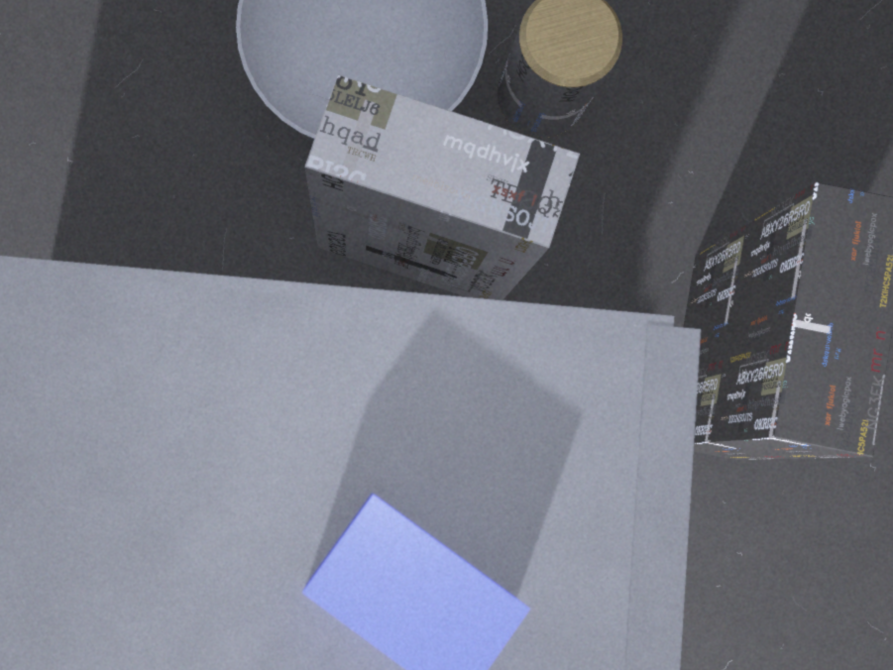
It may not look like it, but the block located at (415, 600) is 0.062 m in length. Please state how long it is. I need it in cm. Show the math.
Physical size: about 6.2 cm (from the question)
So the length is 6.2 cm.
